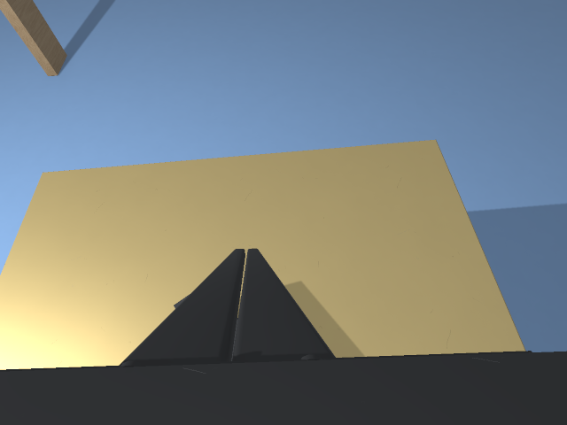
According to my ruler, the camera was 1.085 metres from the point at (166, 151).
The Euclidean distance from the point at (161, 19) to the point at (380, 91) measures 1.04 metres.
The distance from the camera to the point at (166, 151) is 1.085 metres.
